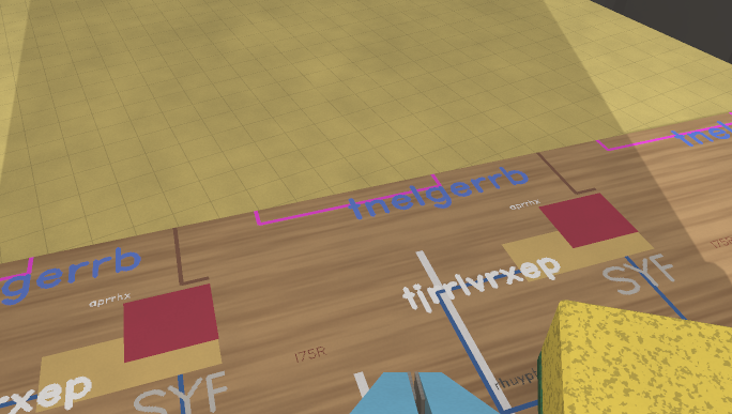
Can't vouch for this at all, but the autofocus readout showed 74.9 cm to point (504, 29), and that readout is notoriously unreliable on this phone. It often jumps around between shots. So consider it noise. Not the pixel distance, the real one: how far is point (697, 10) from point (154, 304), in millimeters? 1483mm
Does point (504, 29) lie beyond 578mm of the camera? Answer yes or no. no
